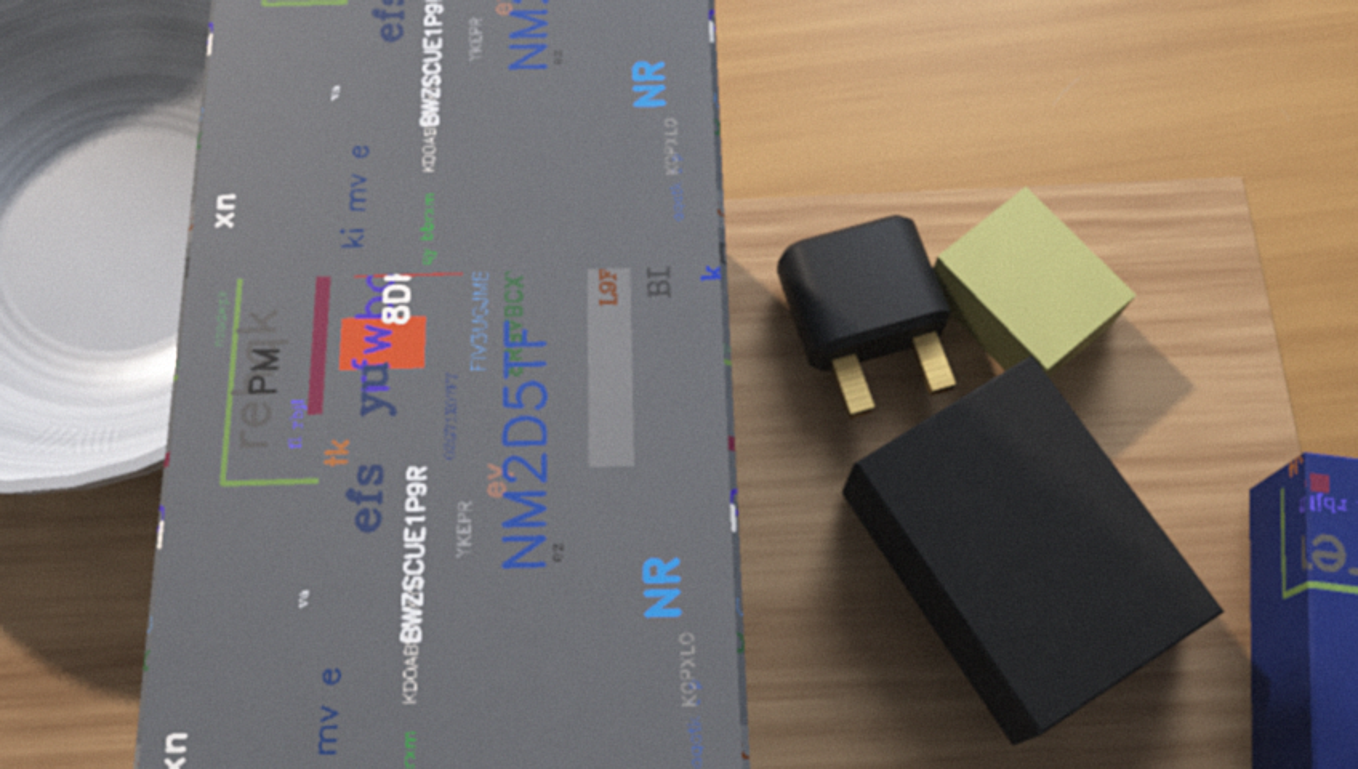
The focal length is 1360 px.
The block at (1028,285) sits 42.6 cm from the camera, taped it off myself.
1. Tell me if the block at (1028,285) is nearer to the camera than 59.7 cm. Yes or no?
yes
